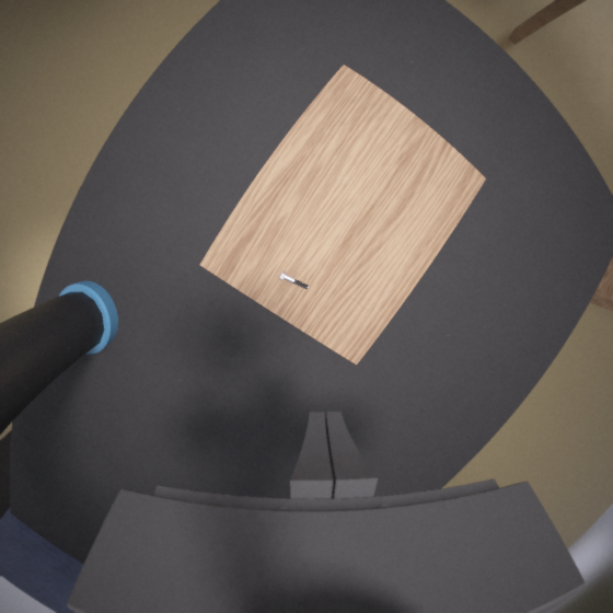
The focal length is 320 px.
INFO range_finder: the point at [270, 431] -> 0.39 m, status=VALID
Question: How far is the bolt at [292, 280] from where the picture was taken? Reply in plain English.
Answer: Depth: 0.331 m.

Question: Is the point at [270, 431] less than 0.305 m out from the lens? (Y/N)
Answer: N

